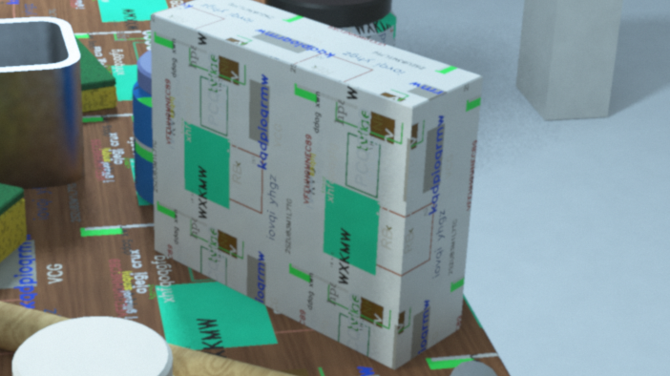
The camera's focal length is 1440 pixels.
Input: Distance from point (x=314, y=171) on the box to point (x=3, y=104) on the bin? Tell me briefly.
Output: About 0.266m.
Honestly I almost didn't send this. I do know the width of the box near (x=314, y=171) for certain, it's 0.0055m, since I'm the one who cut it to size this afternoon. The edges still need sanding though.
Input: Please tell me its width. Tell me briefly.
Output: Roughly 0.204m. The 0.0055m figure must have the wrong number or unit.
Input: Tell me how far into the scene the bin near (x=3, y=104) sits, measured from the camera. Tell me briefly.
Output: 0.952m or so.
